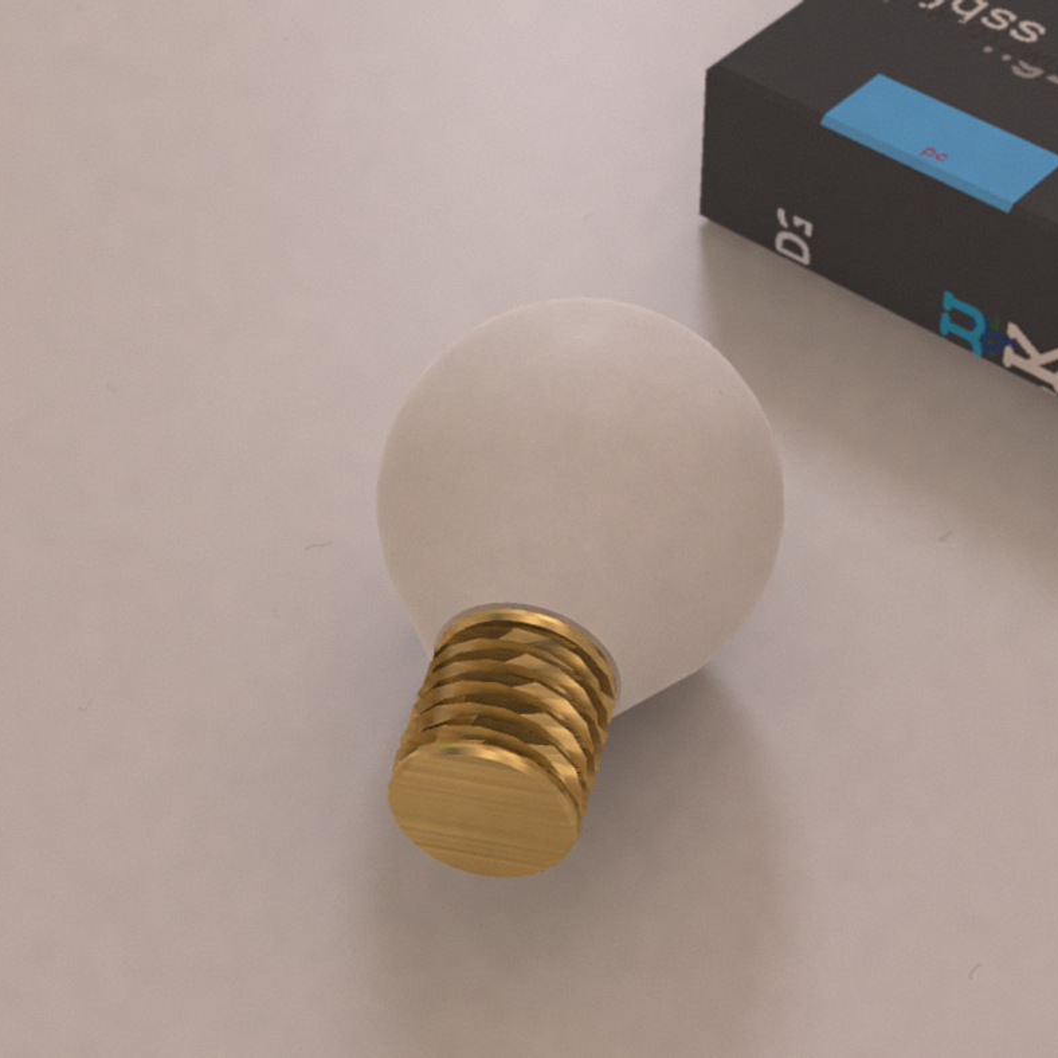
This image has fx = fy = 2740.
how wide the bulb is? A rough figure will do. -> 3 cm, roughly.
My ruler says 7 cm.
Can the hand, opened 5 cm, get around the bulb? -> No.
